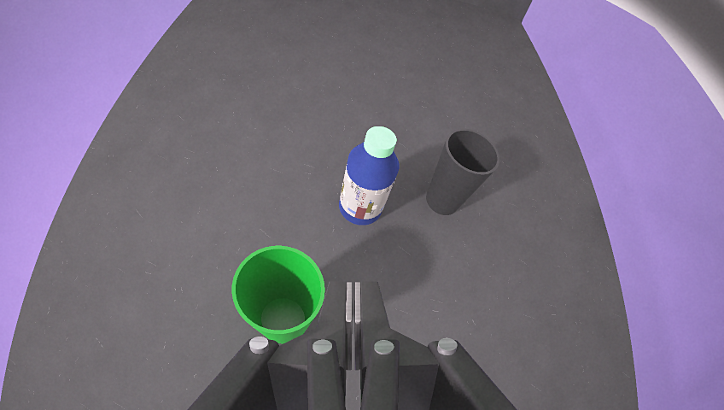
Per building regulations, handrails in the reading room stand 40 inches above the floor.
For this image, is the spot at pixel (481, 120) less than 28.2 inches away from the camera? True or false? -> true
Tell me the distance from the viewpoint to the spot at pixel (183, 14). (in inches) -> 25 inches
